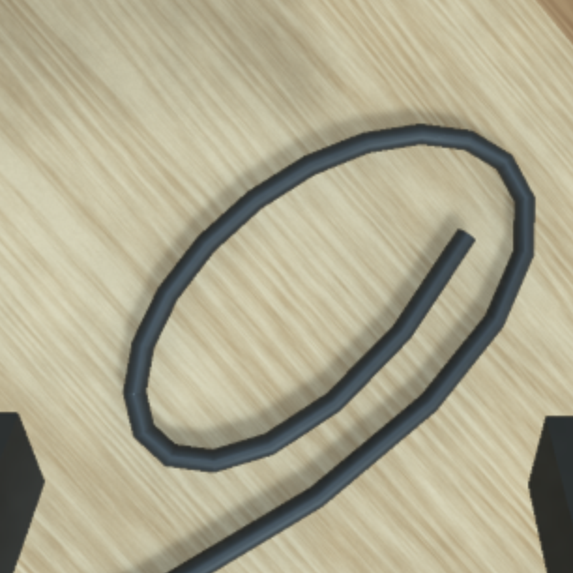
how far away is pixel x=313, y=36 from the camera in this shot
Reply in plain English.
0.226 m.
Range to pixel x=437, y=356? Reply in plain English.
0.229 m from the camera.
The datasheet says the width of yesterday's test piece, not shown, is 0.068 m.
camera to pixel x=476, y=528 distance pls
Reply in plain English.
0.231 m, roughly.
